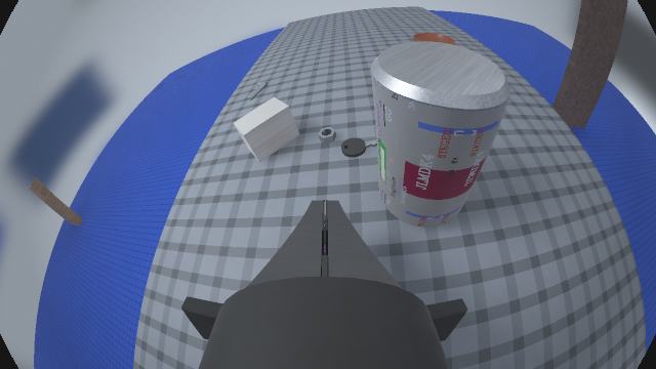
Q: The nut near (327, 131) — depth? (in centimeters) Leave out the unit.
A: 23.5
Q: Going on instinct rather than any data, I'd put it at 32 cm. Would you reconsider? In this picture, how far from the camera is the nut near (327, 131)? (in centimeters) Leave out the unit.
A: 23.5
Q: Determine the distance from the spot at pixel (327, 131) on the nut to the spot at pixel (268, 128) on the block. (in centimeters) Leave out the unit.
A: 6.3
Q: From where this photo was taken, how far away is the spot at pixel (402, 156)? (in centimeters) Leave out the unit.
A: 11
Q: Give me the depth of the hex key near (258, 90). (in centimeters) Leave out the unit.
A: 34.2
